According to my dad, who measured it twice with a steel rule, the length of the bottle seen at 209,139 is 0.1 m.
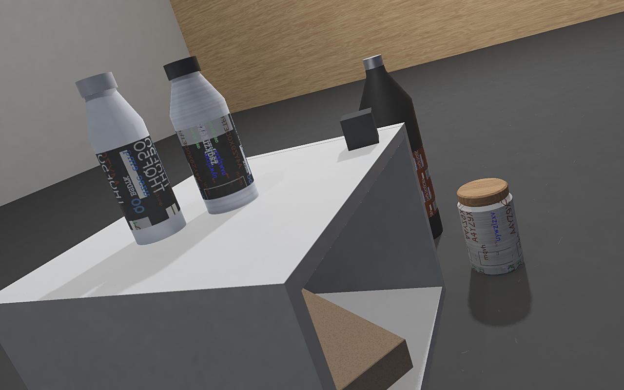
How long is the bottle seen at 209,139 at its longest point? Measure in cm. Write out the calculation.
Actual size ≈ 10.0 cm, as given
Answer: 10.0 cm
